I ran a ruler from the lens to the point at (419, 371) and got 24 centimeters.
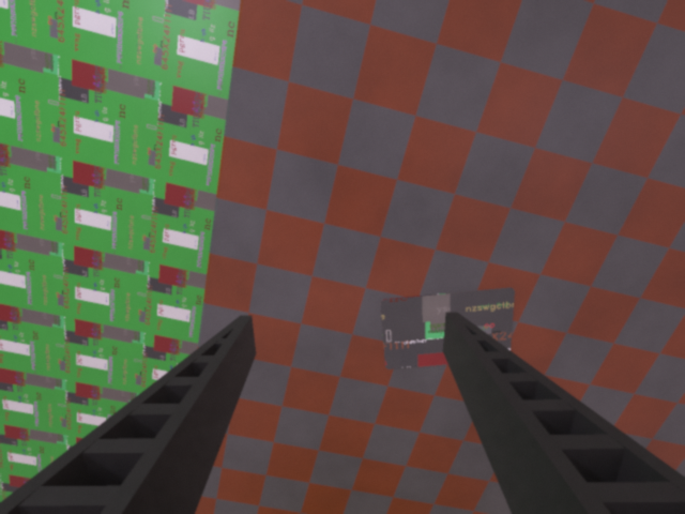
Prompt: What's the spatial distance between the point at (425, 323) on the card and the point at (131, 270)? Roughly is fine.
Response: 94 centimeters

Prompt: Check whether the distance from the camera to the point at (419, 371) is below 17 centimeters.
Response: no

